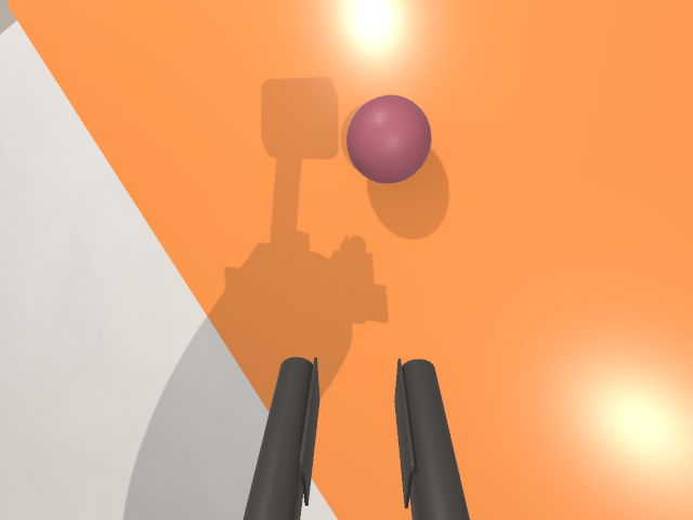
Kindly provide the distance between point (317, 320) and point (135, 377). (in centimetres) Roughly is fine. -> 15 cm
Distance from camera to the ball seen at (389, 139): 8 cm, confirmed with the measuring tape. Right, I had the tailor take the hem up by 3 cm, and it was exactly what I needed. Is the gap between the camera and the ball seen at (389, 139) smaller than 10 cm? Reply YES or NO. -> YES
